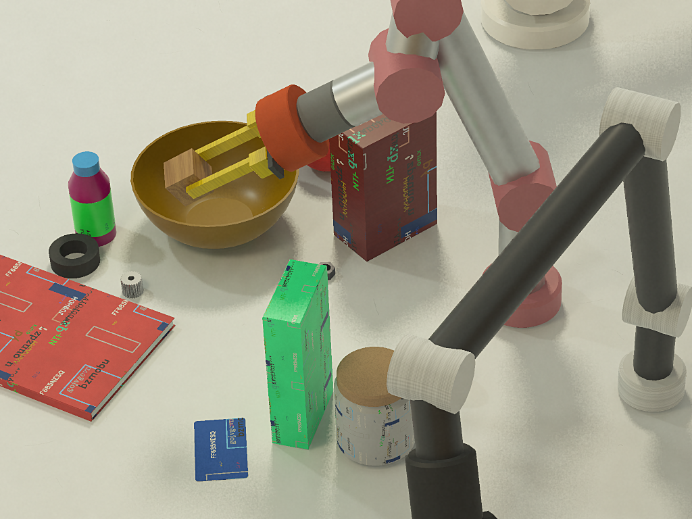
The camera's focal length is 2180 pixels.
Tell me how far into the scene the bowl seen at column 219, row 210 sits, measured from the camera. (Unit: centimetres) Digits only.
254
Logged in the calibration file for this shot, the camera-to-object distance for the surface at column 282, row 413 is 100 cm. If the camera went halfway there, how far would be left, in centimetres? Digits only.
50
